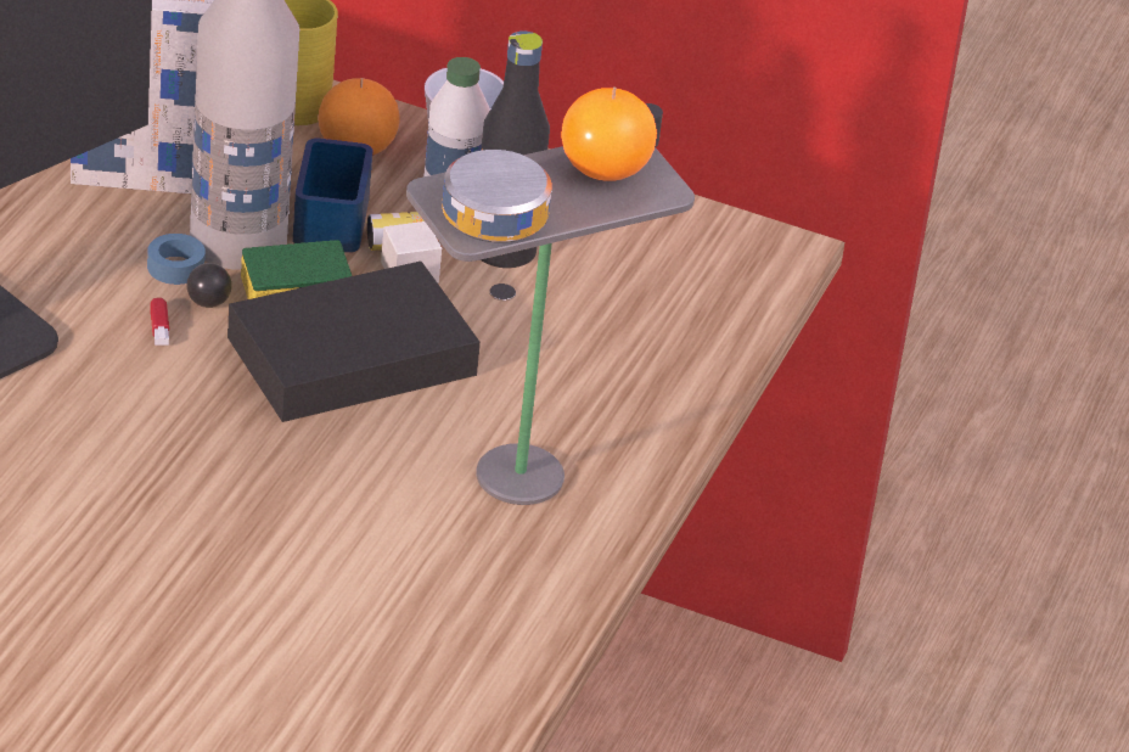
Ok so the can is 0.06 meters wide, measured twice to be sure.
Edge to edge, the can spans 0.06 meters.
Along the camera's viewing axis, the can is 2.07 meters out.
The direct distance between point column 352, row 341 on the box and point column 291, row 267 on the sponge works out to 0.09 meters.
